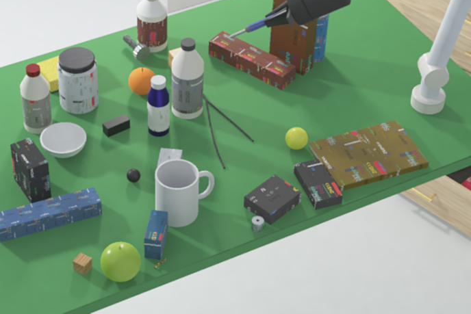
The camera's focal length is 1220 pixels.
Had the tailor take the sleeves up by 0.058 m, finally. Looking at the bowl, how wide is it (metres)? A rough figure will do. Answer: 0.1 m
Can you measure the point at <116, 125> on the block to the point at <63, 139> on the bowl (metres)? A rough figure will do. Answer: 0.1 m
